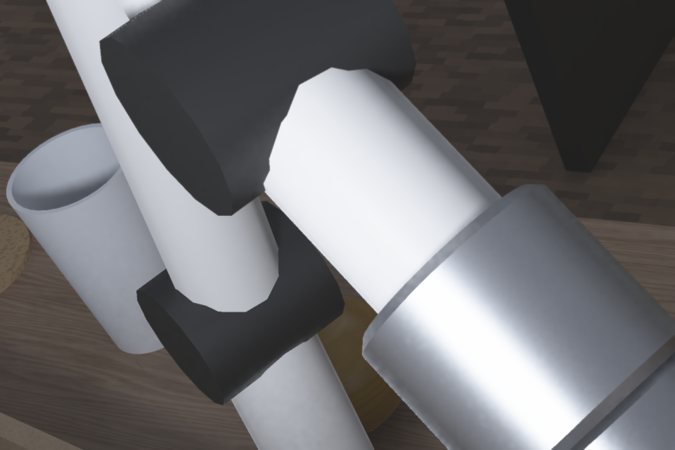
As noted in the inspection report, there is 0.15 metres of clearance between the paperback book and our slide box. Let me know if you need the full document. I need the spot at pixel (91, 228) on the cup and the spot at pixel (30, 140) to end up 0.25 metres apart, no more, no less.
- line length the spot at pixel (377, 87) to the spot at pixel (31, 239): 0.7 metres
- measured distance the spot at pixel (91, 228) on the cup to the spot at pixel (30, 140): 2.16 metres
